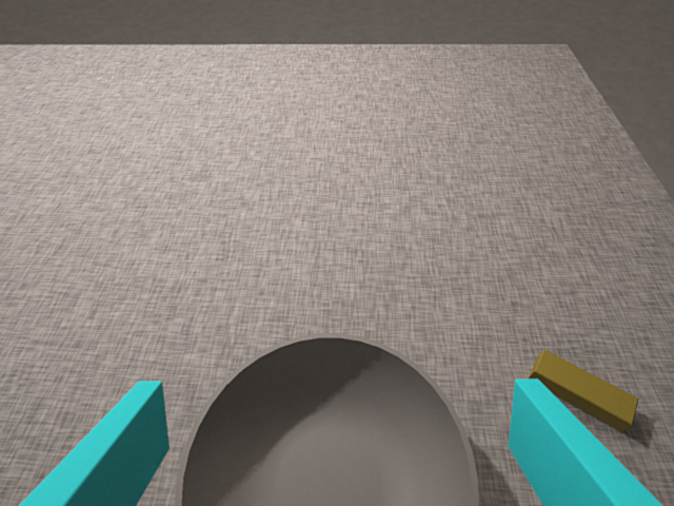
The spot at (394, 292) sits 306 mm from the camera.
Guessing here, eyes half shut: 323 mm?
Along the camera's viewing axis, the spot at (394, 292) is 306 mm out.
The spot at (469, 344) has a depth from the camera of 278 mm.
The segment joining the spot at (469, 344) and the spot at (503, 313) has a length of 37 mm.
